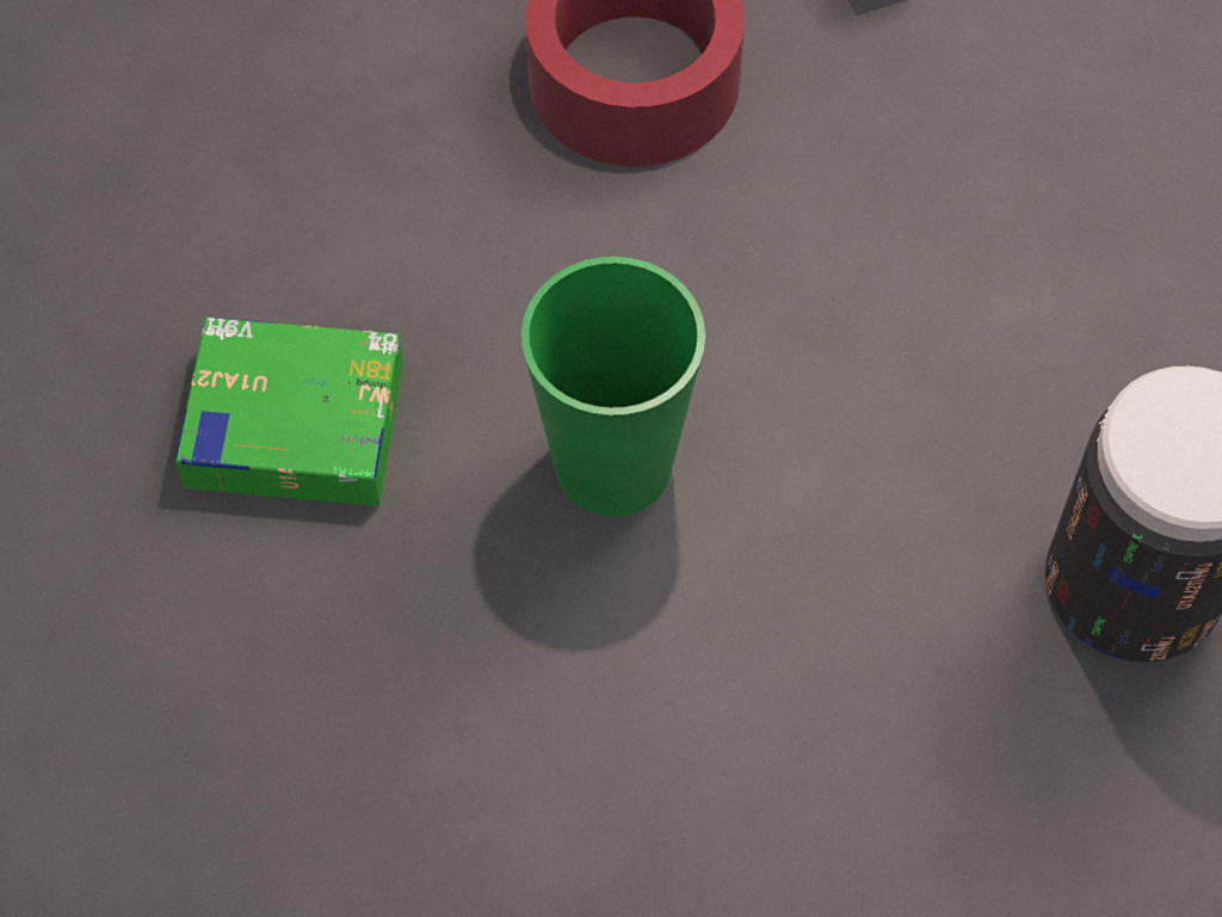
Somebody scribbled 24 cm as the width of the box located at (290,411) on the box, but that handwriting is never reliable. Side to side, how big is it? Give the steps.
Distance from the camera ~ 106.1 cm
Opposite edges: (188, 401), (392, 420)
Span in the image = sqrt((392 - 188)**2 + (420 - 401)**2) = 205 px
Focal length ~ 2410 px
Physical span = distance from the camera * span in the image / focal length = 106.1 * 205 / 2410 = 9.0 cm
